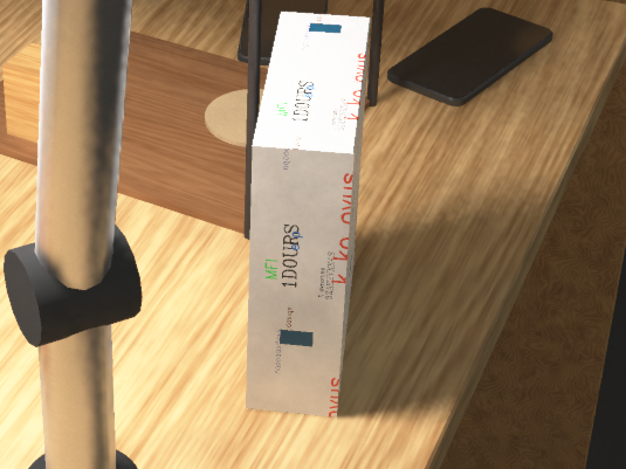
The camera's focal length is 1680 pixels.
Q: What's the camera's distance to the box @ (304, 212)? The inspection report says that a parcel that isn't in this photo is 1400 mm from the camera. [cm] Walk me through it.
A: Real span ≈ 25.9 cm
Endpoints: (288, 411), (316, 15)
Apparent span = √((316 − 288)² + (411 − 15)²) = 397 px
Depth = focal length × real span ÷ apparent span = 1680 × 25.9 ÷ 397 = 109.6 cm
